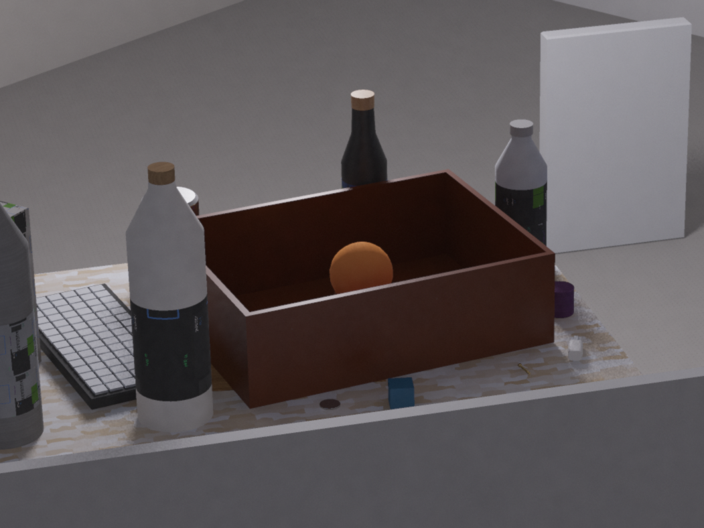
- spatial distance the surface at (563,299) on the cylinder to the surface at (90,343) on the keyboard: 0.59 m
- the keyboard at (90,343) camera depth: 3.01 m
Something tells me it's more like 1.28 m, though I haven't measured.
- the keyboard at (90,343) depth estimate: 3.01 m
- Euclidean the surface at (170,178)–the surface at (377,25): 4.19 m
